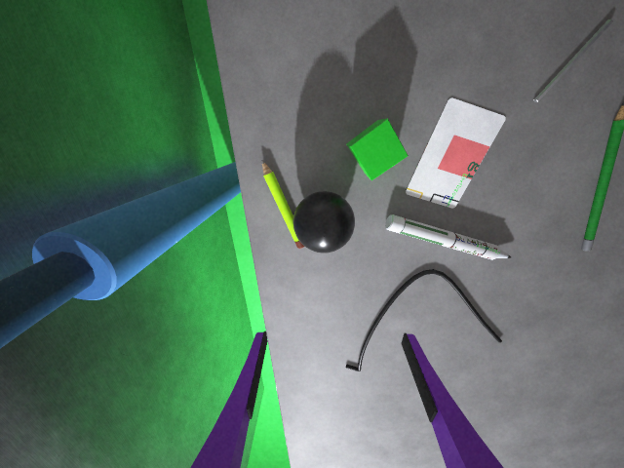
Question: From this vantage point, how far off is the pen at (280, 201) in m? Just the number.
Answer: 0.227

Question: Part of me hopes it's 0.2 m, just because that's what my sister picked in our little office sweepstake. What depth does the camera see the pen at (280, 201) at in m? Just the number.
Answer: 0.227

